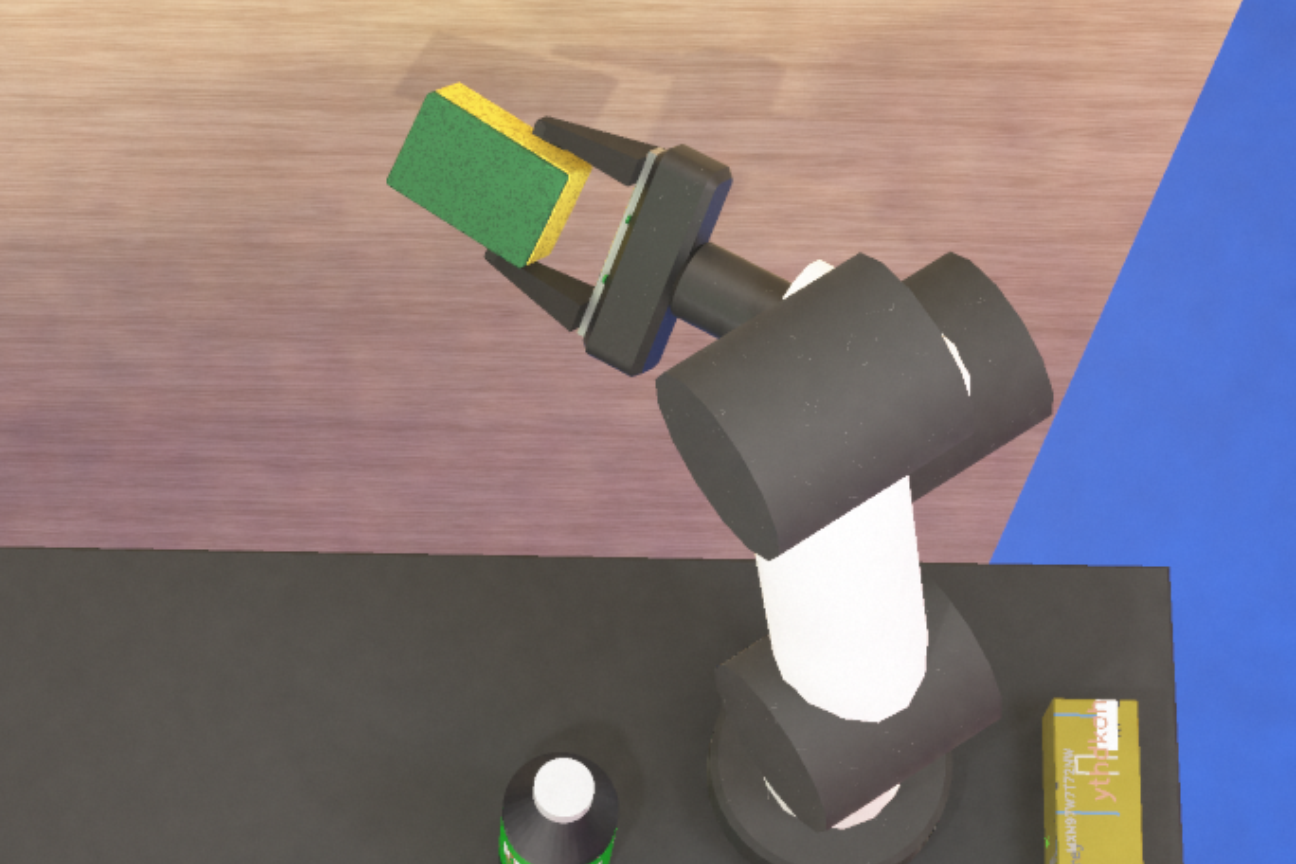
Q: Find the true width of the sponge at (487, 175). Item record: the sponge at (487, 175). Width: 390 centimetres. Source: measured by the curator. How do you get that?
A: 390 centimetres can't be right, so I'll go by the picture.
Distance from the camera ≈ 206.3 cm
Edge pixels: (454, 227), (521, 122)
Apparent size = √((521 − 454)² + (227 − 122)²) = 125 px
Focal length ≈ 4050 px
Real size = distance from the camera × apparent size ÷ focal length = 206.3 × 125 ÷ 4050 = 6.4 cm
